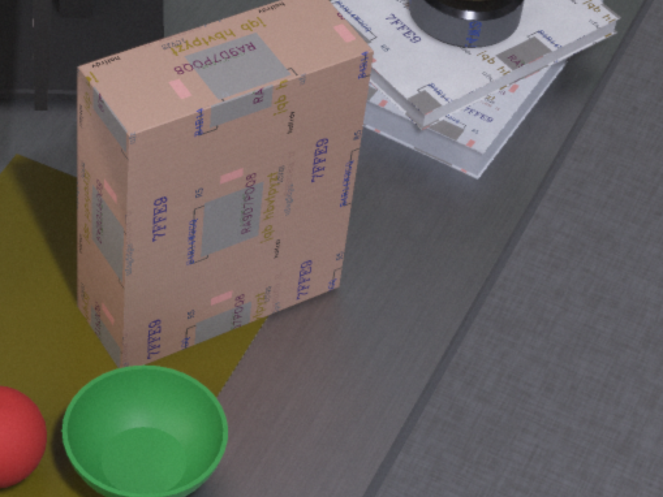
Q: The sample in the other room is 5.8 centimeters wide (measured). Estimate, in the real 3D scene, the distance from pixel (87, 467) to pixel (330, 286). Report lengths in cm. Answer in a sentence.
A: From pixel (87, 467) to pixel (330, 286) it is 22.5 centimeters.
